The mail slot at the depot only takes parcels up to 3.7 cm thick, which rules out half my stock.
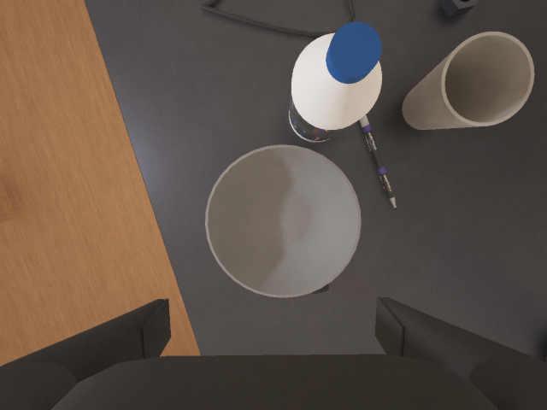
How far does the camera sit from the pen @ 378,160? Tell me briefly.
The depth of the pen @ 378,160 is 32.9 cm.
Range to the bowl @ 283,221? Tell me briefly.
Along the camera's viewing axis, the bowl @ 283,221 is 34.9 cm out.
